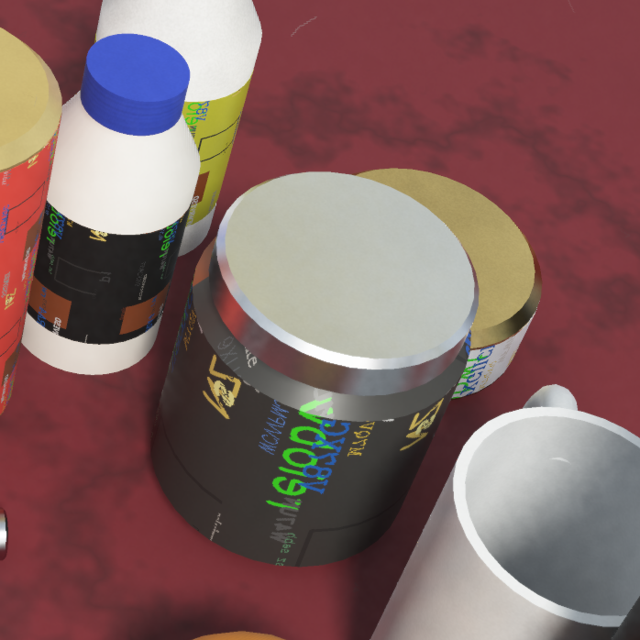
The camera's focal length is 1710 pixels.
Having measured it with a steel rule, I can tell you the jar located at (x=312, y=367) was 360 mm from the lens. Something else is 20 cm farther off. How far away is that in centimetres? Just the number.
56
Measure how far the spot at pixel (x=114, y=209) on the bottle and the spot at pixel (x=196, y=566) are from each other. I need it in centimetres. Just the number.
8.7
